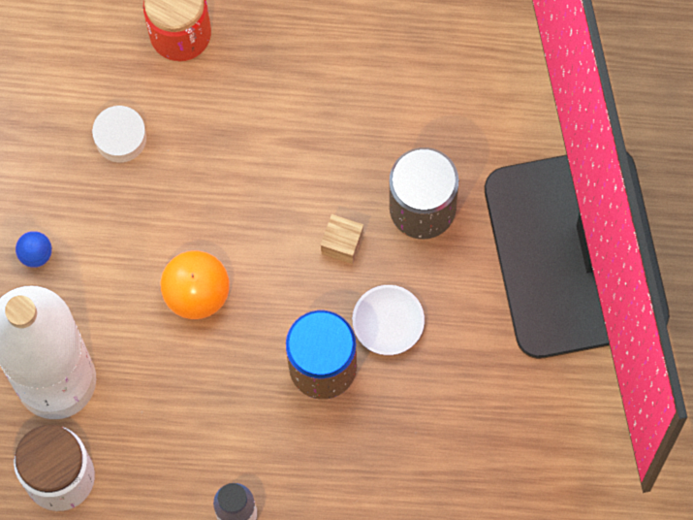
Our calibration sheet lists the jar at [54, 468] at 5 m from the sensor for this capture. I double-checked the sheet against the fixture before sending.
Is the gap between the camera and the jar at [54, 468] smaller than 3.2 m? no
